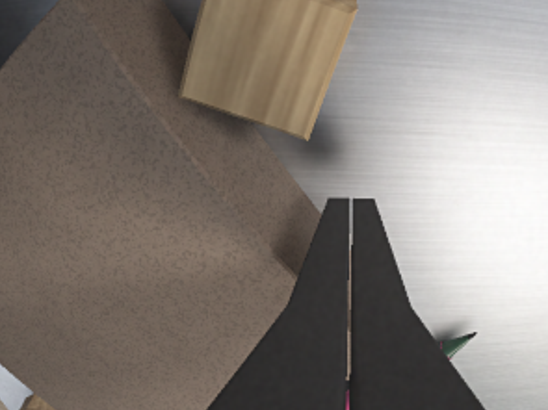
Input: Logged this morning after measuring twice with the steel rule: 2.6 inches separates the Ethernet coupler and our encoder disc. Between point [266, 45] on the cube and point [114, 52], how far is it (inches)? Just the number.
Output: 1.4
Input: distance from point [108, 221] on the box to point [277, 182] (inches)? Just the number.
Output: 2.1
